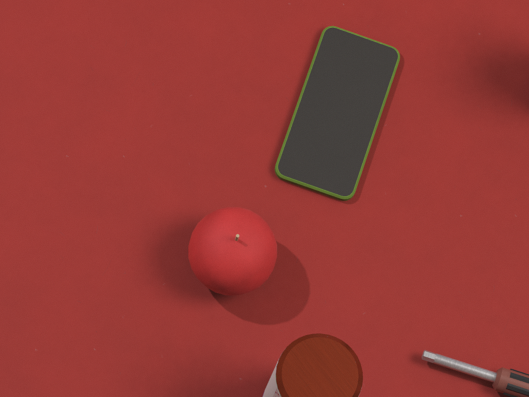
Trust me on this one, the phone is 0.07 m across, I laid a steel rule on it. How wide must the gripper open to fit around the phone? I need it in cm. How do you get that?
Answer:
Physical size = 7.0 cm (your figure)
Answer: 7.0 cm
